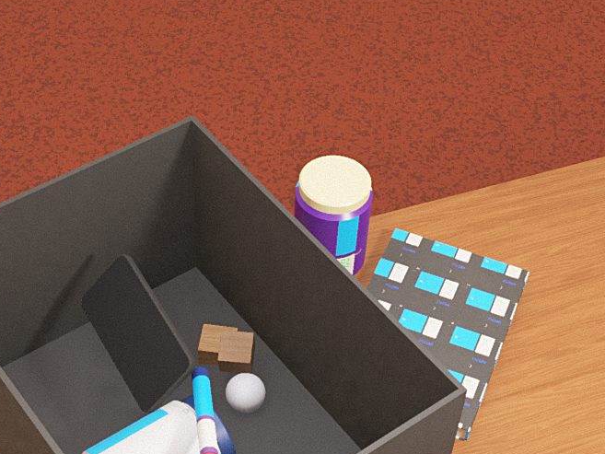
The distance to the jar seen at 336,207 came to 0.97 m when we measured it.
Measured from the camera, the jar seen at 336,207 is 0.97 m away.
